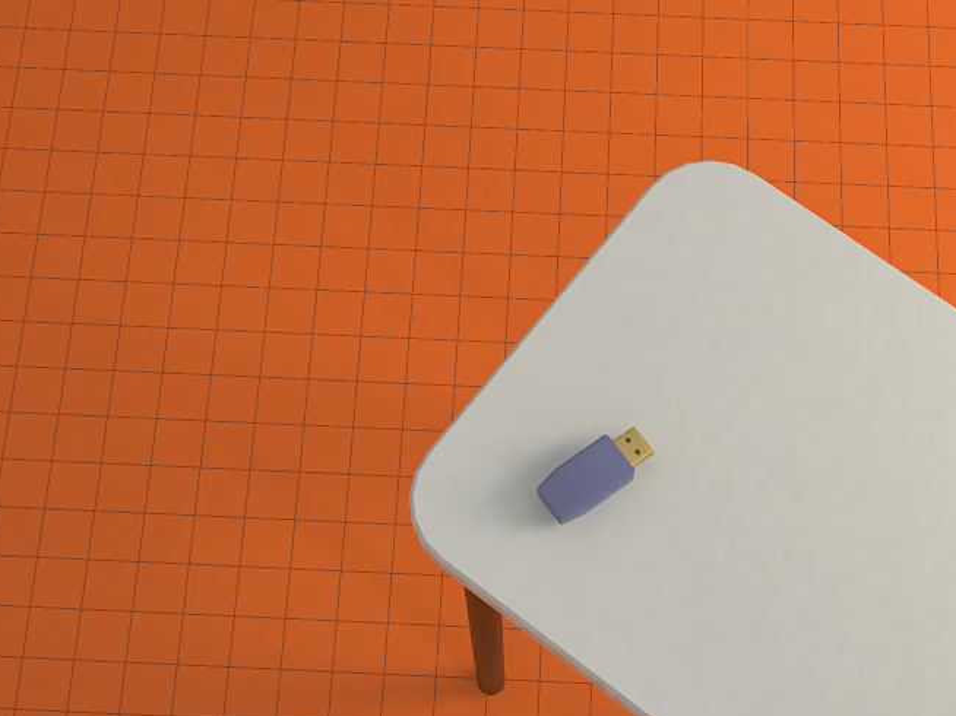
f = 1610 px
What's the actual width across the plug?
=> Just about 12 mm.
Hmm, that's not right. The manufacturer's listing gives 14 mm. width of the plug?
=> It's 14 mm.
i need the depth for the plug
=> 436 mm from the camera.
